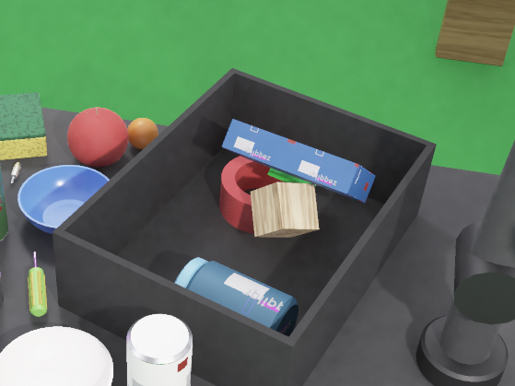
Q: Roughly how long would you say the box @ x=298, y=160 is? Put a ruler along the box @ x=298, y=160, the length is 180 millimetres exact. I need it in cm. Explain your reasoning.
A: Real size ≈ 18.0 cm (as stated)
No estimate is needed, so the answer is 18.0 cm.
